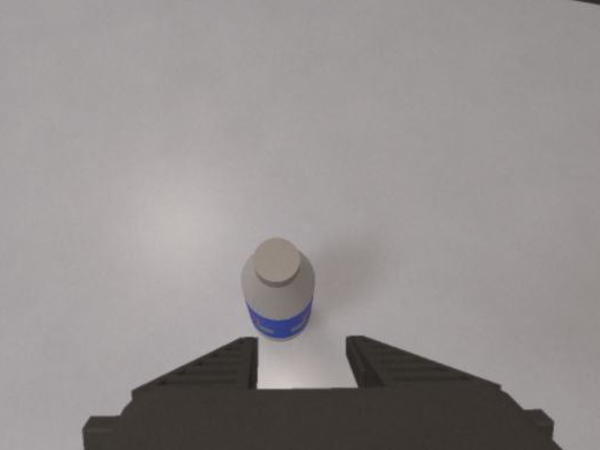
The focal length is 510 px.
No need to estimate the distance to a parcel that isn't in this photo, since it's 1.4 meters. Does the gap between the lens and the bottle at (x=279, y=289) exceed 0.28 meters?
Yes.
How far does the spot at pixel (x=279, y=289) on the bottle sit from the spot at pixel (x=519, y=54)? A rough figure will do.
It's about 0.41 meters.
